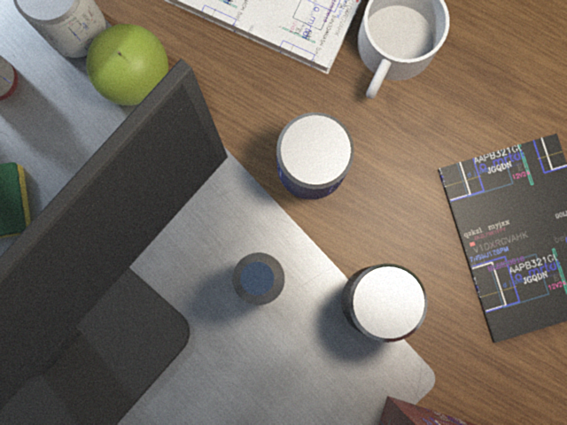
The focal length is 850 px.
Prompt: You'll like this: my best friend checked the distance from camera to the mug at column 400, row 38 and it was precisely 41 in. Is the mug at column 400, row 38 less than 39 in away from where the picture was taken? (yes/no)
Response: No

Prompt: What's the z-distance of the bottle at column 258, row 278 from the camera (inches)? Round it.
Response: About 34 in

